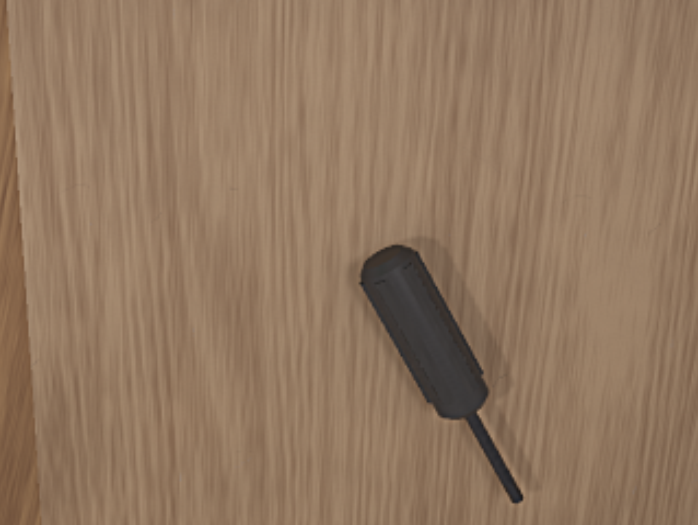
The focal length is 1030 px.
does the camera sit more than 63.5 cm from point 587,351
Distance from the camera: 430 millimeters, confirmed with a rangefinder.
No
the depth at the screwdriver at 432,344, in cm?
40
